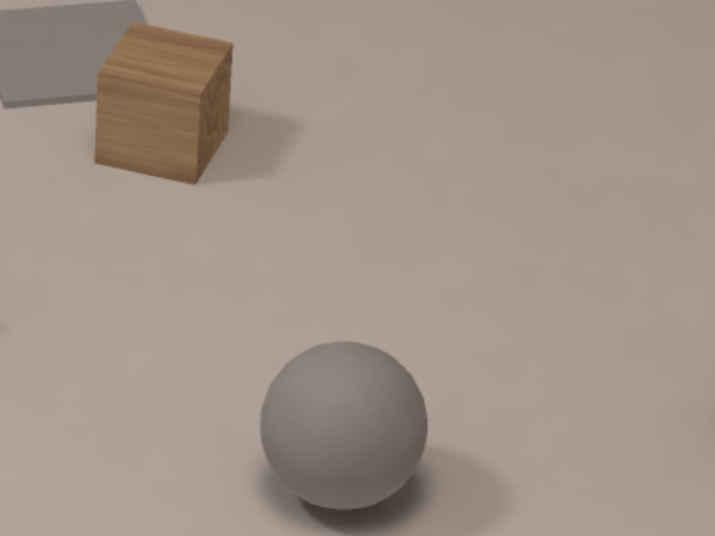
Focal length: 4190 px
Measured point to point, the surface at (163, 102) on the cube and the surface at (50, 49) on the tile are 0.1 m apart.
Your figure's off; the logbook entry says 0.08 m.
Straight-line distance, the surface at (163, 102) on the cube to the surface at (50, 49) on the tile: 0.08 m.
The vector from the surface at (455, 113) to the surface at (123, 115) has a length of 0.11 m.
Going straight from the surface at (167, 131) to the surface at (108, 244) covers 0.04 m.
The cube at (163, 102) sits 1.25 m from the camera.
